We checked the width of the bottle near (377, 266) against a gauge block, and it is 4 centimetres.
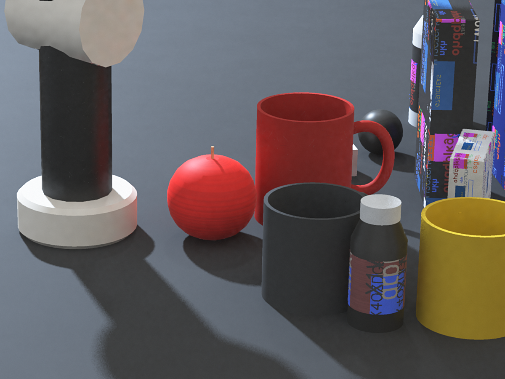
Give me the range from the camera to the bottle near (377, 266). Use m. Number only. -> 1.26
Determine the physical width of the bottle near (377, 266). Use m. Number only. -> 0.04
